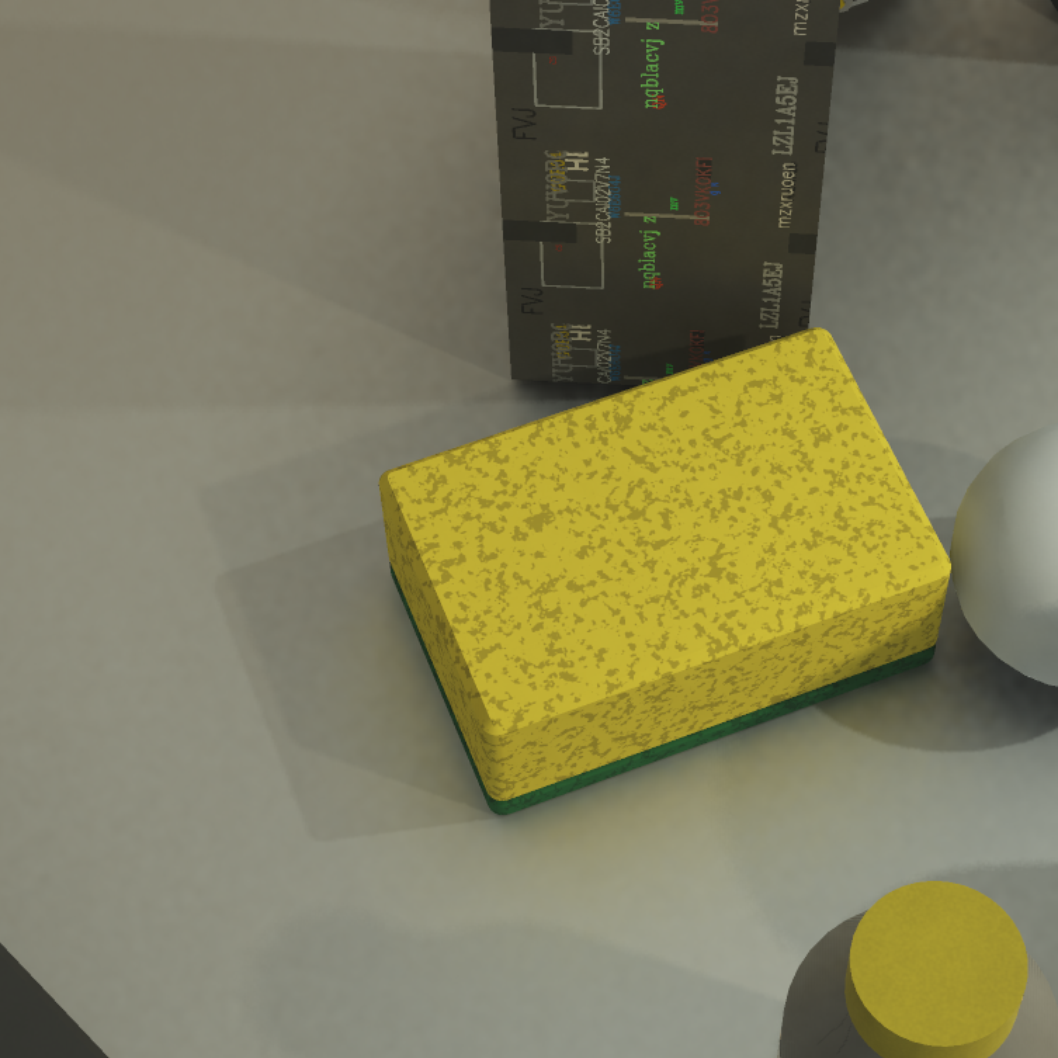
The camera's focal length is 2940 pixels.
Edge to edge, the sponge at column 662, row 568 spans 3 in.
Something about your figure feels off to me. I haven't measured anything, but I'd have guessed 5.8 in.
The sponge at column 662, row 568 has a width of 3 in.
